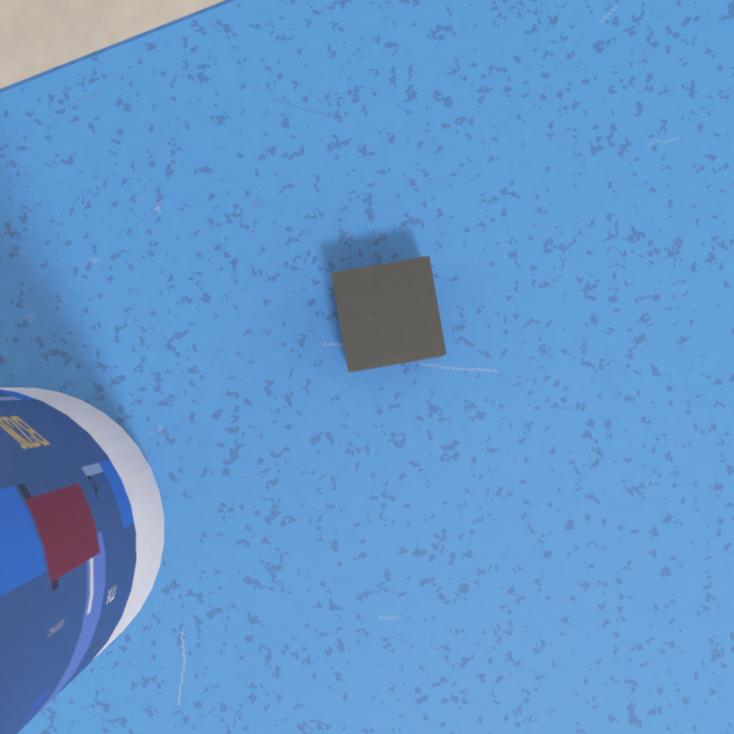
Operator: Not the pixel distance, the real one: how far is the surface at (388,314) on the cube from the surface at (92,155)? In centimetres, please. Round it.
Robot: 11 cm.
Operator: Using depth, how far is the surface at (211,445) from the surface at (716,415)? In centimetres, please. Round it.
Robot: 16 cm.
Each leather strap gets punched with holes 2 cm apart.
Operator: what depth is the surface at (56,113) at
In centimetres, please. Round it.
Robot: 34 cm.
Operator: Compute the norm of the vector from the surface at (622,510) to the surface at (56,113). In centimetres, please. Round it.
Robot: 21 cm.
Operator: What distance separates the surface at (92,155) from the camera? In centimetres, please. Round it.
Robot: 34 cm.
